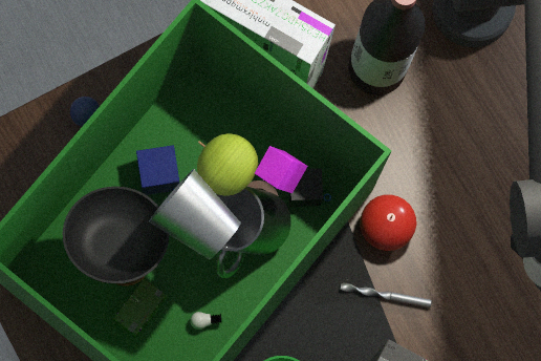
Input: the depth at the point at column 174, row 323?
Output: 222 centimeters
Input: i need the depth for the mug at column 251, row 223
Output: 223 centimeters
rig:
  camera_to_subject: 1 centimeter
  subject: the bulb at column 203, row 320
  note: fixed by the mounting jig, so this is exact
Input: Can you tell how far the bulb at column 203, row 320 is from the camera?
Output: 1 centimeter can't be right. It looks like about 220 centimeters.
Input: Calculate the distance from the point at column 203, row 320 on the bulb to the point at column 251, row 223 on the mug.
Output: 14 centimeters
